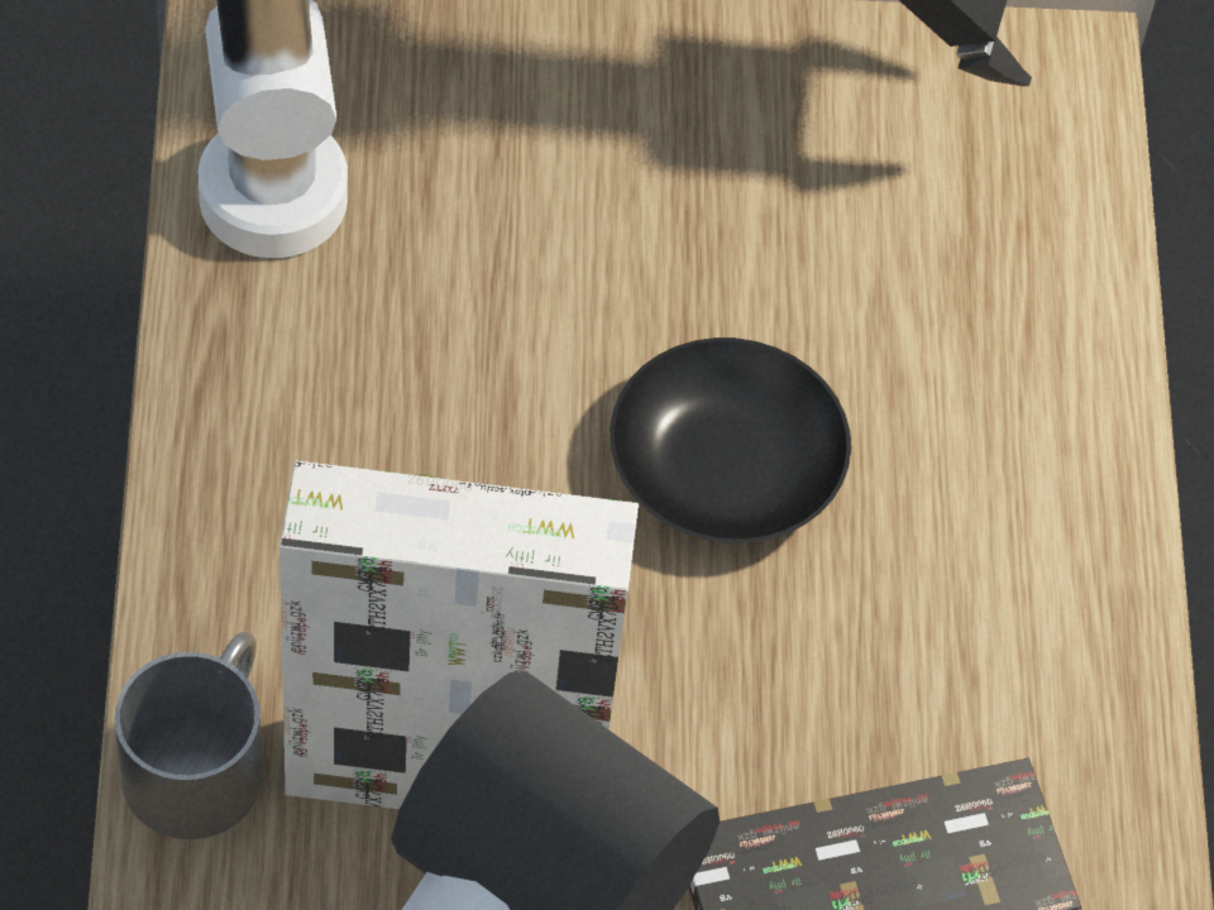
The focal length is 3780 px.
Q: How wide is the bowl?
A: about 0.5 ft
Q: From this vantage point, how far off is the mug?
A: about 7.5 ft
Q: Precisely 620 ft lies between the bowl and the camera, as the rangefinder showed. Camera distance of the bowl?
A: 620 ft can't be right. It looks like about 7.9 ft.
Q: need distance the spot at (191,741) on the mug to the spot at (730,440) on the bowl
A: about 1.3 ft
